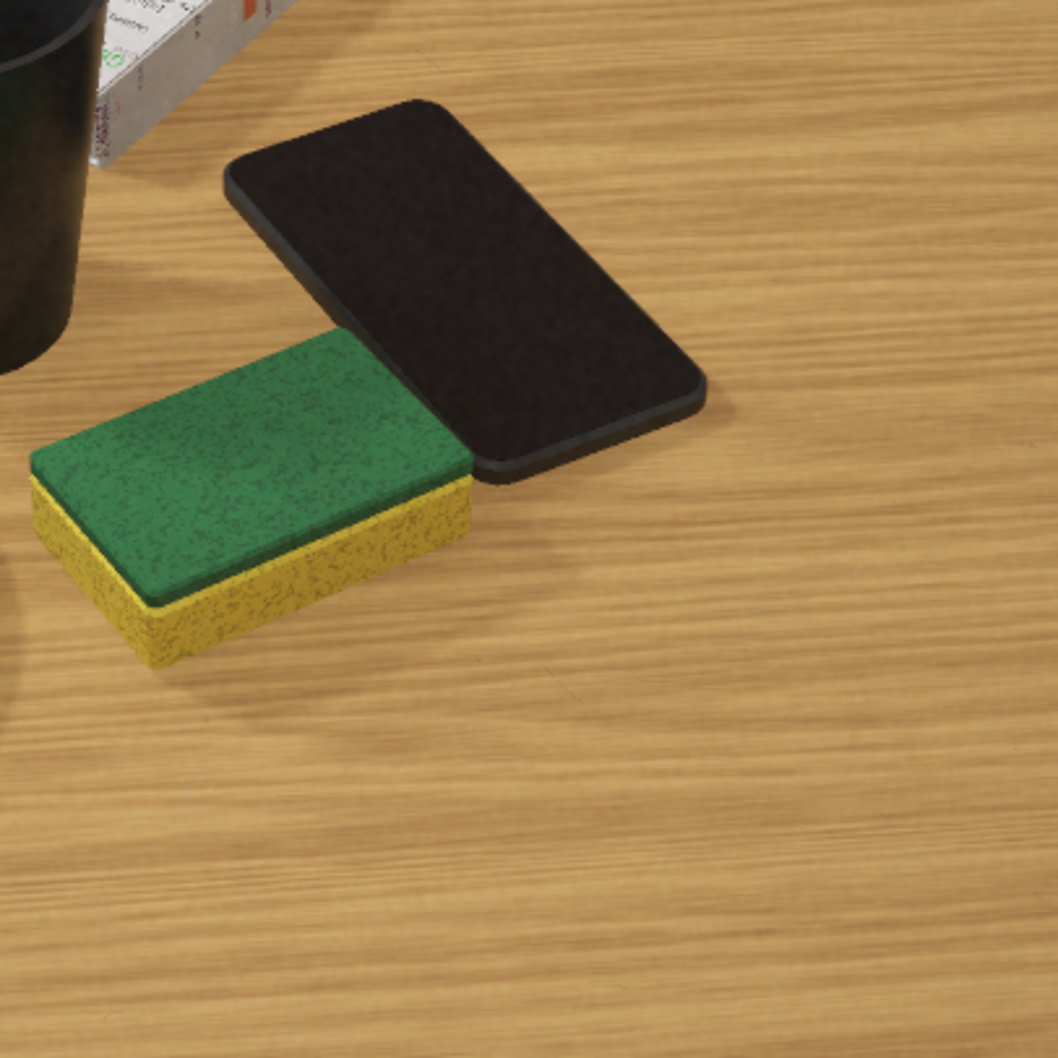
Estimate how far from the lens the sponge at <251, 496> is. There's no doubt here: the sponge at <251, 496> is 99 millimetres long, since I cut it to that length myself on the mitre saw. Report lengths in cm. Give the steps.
True size = 9.9 cm (as stated)
Endpoints: (69, 572), (432, 413)
Size in pixels = √((432 - 69)² + (572 - 413)²) = 396 px
Focal length ≈ 3790 px
Depth = focal length × true size / size in pixels = 3790 × 9.9 / 396 = 94.8 cm
